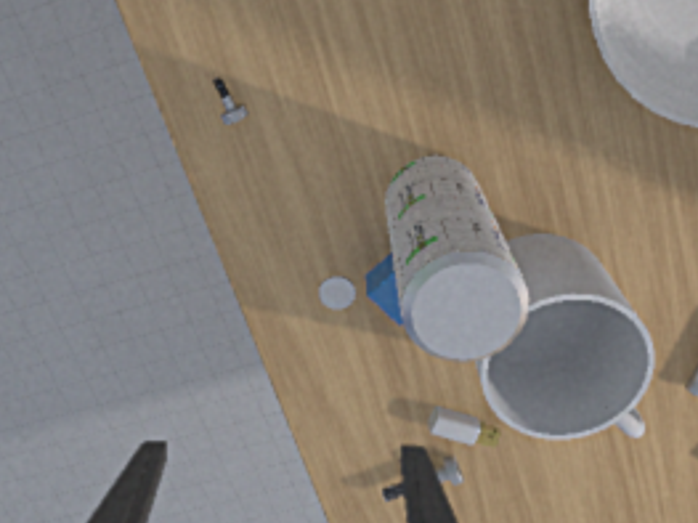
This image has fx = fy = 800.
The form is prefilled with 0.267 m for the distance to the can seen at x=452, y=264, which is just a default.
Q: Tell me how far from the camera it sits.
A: 0.323 m, roughly.
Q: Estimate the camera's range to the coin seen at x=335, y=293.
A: Close to 0.476 m.
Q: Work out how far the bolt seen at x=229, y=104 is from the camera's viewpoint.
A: It's about 0.418 m away.
